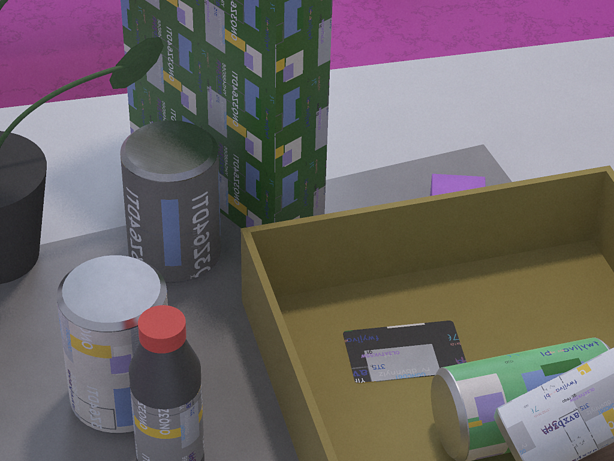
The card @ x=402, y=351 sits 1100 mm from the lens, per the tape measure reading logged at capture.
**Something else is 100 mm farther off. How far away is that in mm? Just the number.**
1200

